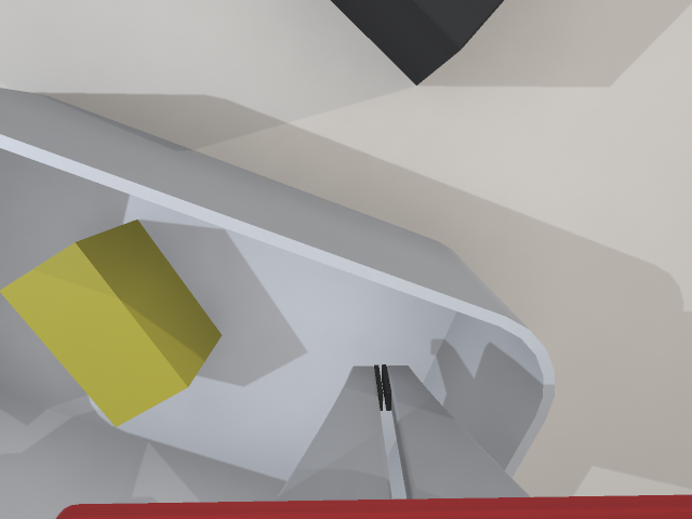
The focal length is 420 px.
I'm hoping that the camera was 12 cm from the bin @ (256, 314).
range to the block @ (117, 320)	12 cm
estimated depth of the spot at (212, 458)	18 cm
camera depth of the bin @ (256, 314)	16 cm
